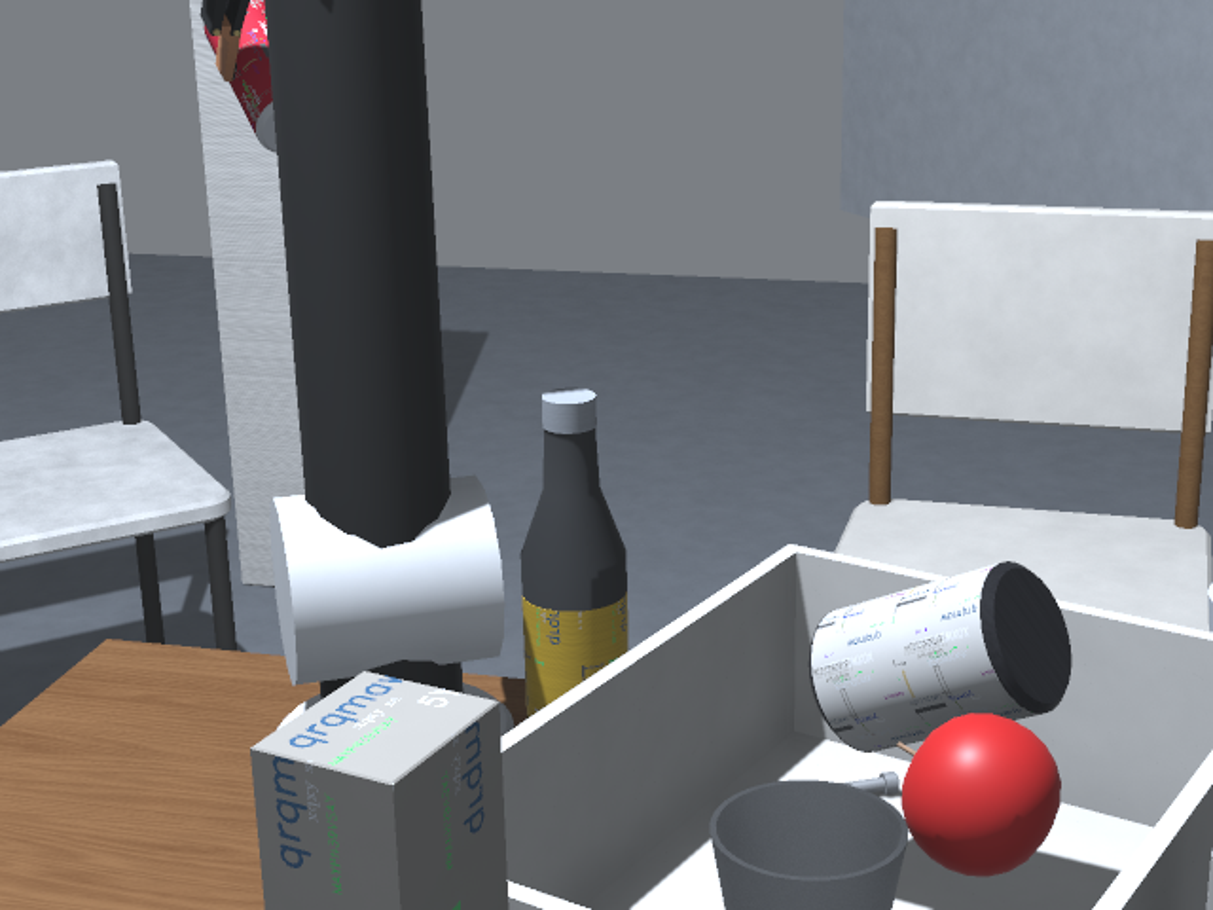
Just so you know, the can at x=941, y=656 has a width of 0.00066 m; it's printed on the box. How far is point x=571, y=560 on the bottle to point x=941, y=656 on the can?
It comes to 0.24 m.
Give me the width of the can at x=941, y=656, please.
I think there's been a mix-up: it looks like 0.06 m, not 0.00066 m.
